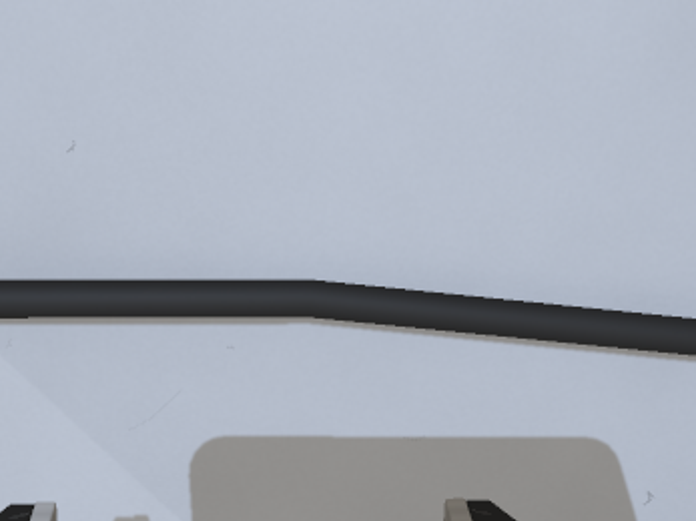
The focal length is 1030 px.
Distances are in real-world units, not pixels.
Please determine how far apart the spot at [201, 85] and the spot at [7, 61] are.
Around 0.025 m.
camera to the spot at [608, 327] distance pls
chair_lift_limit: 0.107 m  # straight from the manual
Roughly 0.146 m from the viewpoint.
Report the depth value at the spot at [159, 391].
I'd estimate 0.149 m.
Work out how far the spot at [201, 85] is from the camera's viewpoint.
Estimated at 0.133 m.
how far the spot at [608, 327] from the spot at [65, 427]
Close to 0.078 m.
